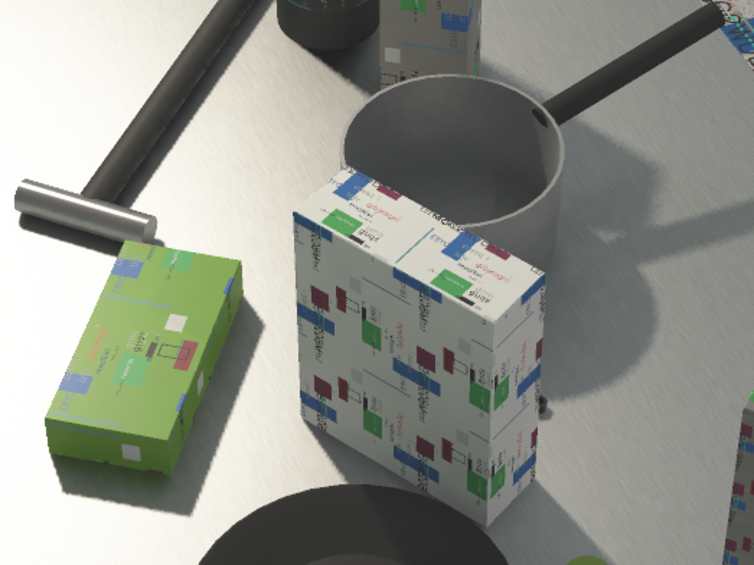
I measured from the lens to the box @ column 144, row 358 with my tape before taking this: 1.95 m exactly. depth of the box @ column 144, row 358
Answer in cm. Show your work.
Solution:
Distance from the camera = 195.0 cm (as stated)
So the depth is 195.0 cm.
